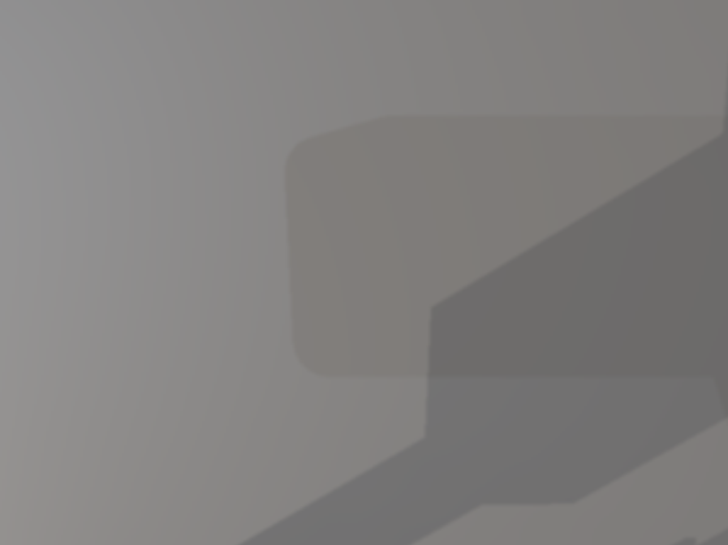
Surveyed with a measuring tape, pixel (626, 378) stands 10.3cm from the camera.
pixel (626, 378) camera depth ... 10.3cm
